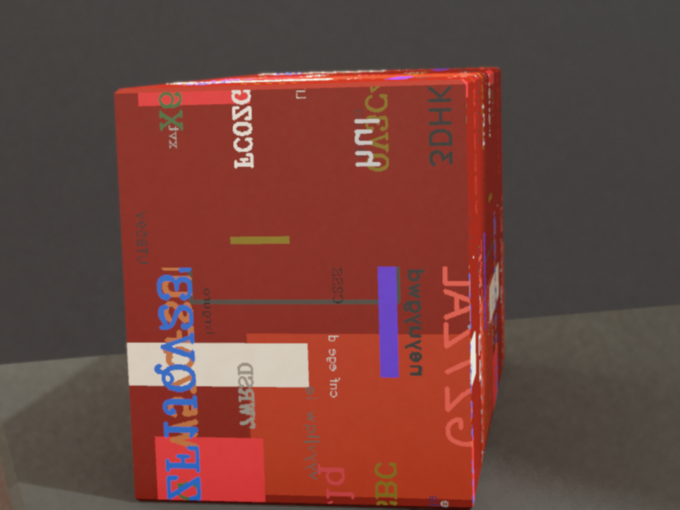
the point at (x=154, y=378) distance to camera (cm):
26.6
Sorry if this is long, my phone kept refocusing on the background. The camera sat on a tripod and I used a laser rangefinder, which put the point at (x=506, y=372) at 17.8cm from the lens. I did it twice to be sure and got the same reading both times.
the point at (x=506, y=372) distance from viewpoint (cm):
17.8
